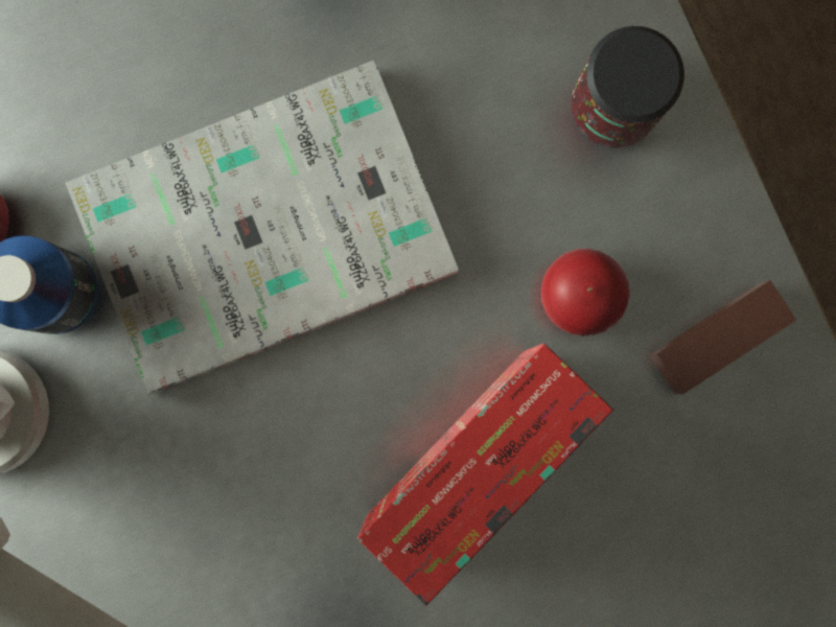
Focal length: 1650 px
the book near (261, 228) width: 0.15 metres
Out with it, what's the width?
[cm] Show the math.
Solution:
Actual span = 15.0 cm, as given
No estimate is needed, so the answer is 15.0 cm.
